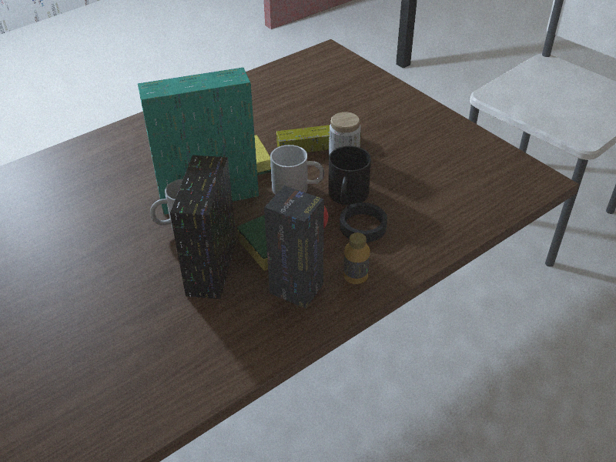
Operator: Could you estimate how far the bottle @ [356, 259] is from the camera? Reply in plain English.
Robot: About 1261 millimetres from the camera.
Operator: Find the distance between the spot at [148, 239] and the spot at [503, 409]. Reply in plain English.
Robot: Approximately 1075 millimetres.
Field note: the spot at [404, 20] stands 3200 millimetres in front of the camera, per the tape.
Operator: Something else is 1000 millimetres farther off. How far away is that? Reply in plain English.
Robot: It works out to 4200 millimetres.
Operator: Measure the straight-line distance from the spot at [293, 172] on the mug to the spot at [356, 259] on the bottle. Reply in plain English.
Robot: 288 millimetres
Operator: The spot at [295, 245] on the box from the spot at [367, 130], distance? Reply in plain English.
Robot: 624 millimetres
